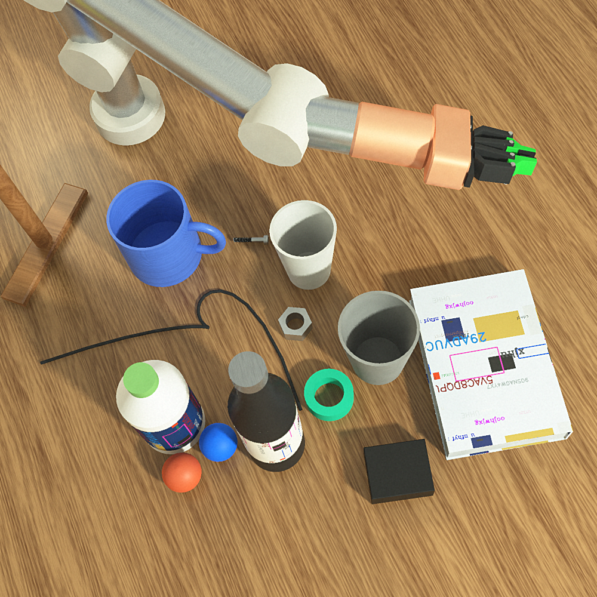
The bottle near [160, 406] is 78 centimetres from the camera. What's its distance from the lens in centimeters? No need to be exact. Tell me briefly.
78 centimetres from the camera.
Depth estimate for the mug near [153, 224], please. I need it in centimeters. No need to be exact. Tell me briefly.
That's 99 centimetres.
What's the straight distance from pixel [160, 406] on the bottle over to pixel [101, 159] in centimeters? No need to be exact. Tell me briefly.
It comes to 40 centimetres.
